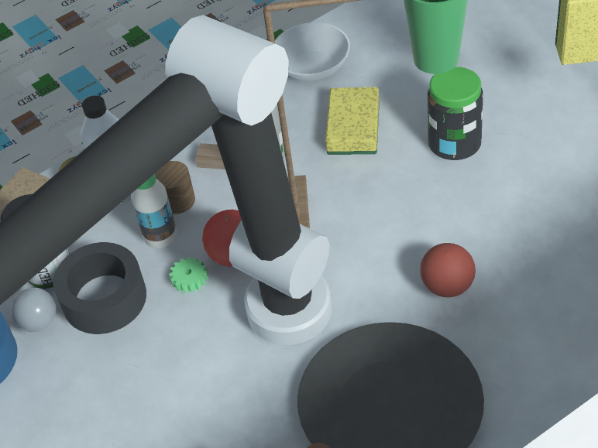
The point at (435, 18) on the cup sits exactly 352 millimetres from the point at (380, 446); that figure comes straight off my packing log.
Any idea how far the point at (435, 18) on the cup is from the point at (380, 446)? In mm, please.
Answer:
352 millimetres
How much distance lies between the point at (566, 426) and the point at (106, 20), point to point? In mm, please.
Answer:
Straight line: 1858 millimetres.
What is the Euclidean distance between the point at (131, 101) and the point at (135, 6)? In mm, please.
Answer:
Straight line: 287 millimetres.
